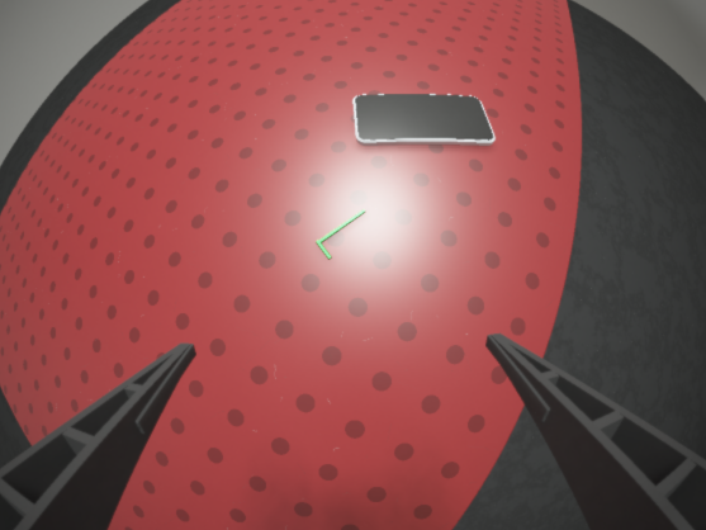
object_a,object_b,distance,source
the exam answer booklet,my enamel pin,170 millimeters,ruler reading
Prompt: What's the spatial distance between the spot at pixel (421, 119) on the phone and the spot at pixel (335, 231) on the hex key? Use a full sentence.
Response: The vector from the spot at pixel (421, 119) on the phone to the spot at pixel (335, 231) on the hex key has a length of 147 millimeters.

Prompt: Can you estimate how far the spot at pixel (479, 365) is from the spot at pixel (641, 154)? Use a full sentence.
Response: The direct distance between the spot at pixel (641, 154) and the spot at pixel (479, 365) works out to 2379 millimeters.

